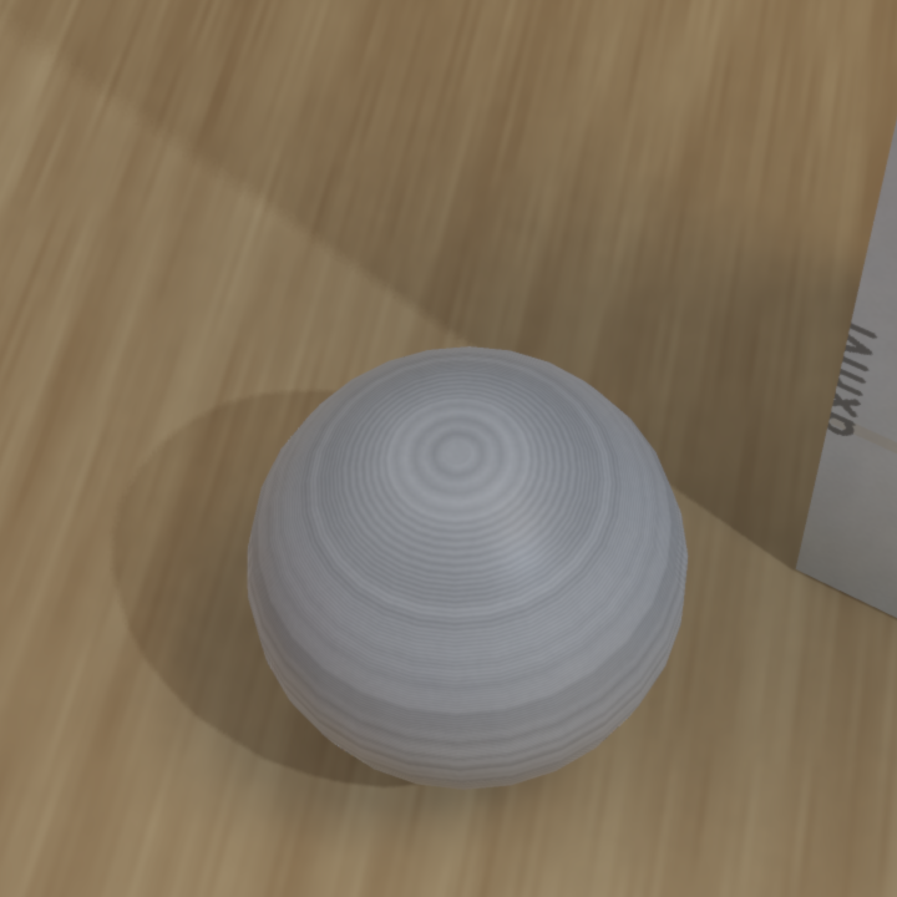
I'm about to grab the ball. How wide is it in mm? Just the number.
54
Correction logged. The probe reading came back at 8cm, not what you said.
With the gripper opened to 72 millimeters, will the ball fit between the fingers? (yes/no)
No
